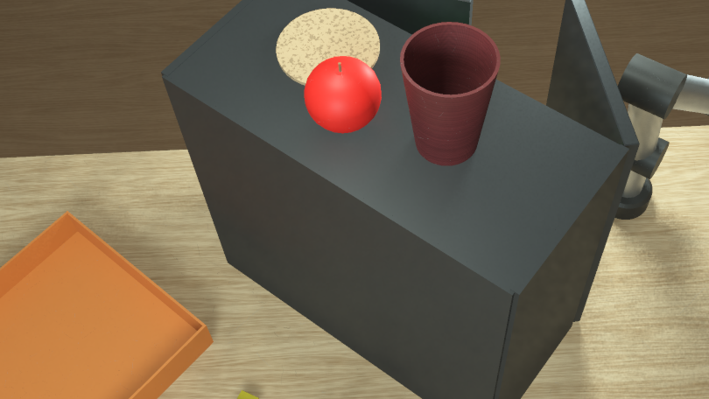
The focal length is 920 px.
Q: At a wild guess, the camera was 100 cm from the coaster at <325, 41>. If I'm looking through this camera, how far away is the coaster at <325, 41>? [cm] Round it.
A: Approximately 92 cm
